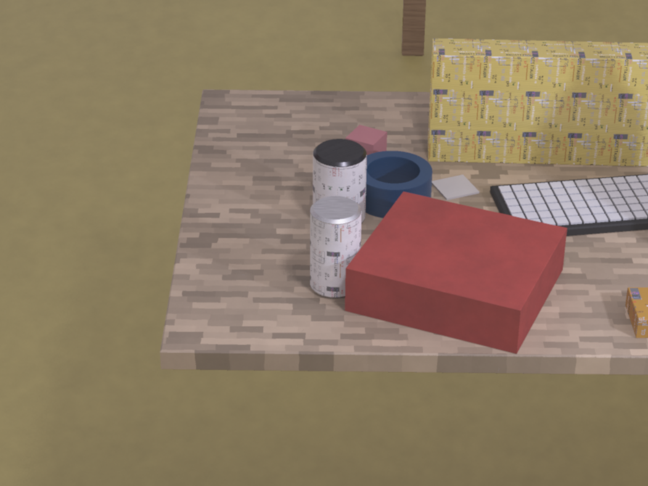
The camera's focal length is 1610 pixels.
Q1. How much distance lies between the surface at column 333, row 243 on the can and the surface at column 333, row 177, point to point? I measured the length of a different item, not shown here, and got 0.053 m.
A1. 0.17 m

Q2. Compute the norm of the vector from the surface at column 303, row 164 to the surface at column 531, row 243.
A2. 0.44 m

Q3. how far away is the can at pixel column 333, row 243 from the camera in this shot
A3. 2.06 m

